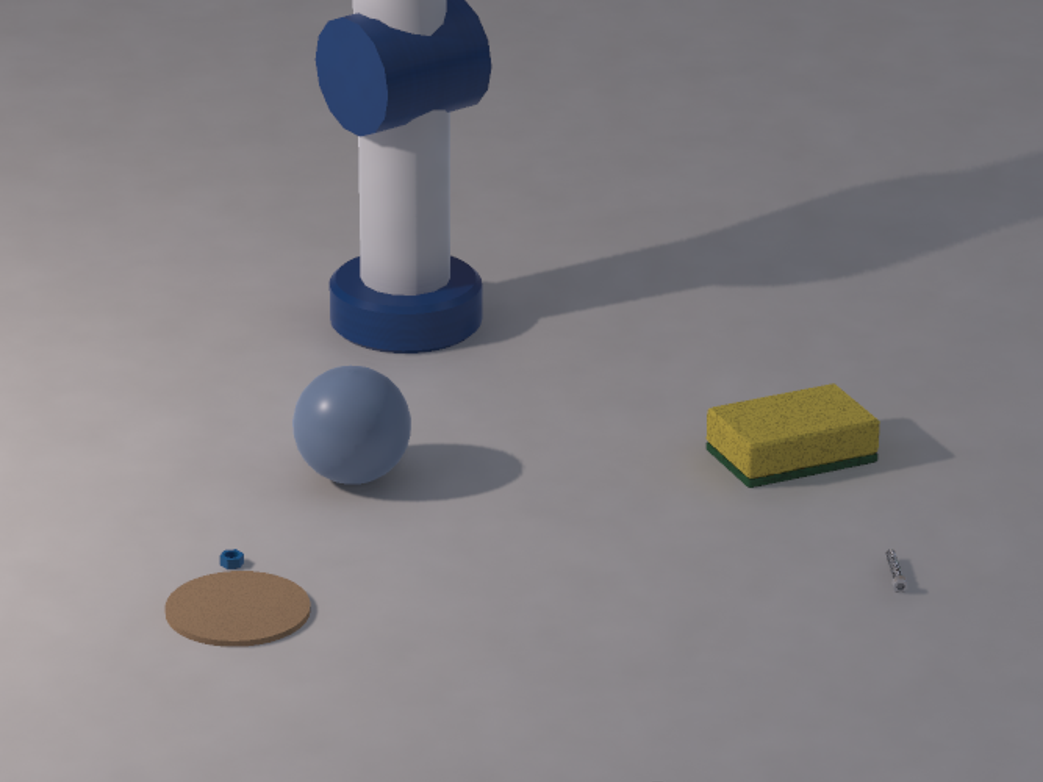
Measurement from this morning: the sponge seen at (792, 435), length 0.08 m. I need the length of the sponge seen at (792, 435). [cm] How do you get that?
True span = 8.0 cm (as stated)
No estimate is needed, so the answer is 8.0 cm.
